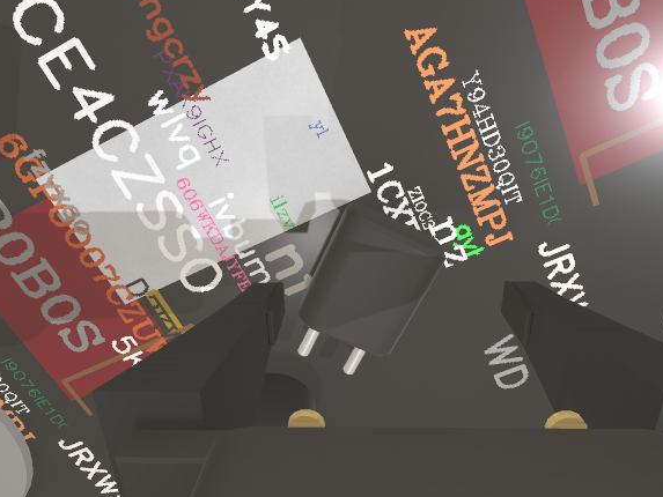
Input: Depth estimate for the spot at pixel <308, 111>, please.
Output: 14.2 cm
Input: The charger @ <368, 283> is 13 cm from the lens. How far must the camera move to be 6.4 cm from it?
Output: 6.6 cm
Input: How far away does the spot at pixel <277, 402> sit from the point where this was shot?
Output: 15.3 cm
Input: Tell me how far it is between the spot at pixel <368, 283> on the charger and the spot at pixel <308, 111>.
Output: 5.7 cm
